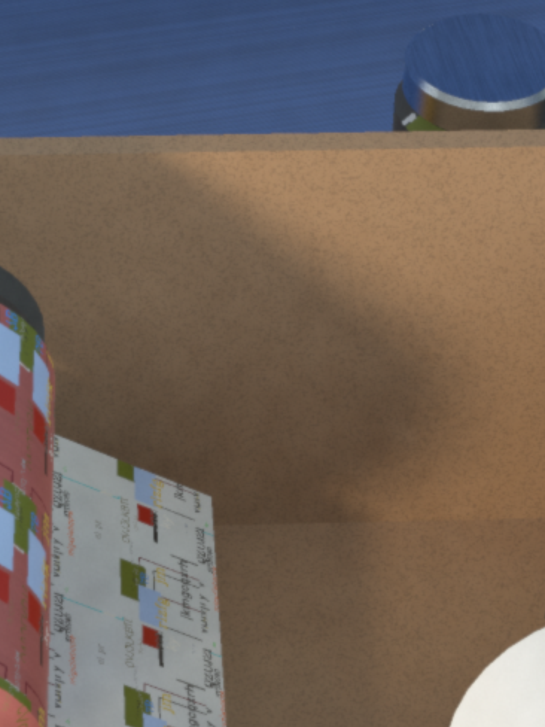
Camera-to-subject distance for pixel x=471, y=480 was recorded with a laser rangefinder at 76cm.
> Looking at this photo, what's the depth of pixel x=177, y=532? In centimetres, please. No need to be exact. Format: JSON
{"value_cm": 70}
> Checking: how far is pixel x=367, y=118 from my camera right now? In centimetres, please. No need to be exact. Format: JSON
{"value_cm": 92}
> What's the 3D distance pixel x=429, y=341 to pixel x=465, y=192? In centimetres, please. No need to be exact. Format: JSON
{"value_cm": 5}
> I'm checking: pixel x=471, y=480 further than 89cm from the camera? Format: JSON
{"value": false}
